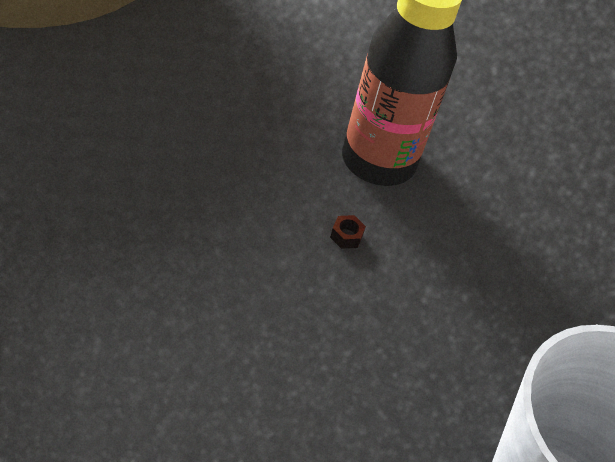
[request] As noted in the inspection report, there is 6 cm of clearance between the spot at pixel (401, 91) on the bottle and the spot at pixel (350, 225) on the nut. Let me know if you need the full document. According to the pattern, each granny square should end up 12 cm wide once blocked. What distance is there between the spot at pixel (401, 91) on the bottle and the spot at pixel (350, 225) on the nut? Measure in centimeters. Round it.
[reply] 6 cm
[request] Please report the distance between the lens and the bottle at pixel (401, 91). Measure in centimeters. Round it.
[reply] Roughly 34 cm
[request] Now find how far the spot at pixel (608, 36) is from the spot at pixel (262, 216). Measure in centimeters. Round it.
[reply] Roughly 25 cm
